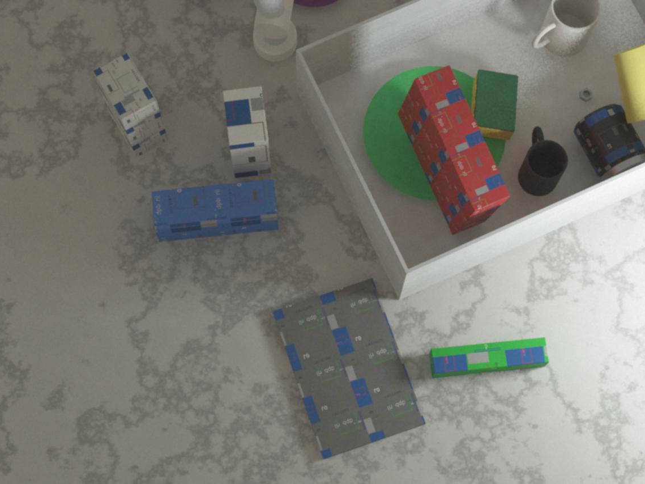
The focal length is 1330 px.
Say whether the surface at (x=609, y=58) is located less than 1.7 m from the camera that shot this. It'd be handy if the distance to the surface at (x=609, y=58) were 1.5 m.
nope
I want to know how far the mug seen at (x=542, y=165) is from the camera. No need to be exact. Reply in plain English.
2.2 m.
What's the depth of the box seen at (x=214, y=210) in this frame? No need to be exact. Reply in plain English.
Its depth is about 2.1 m.
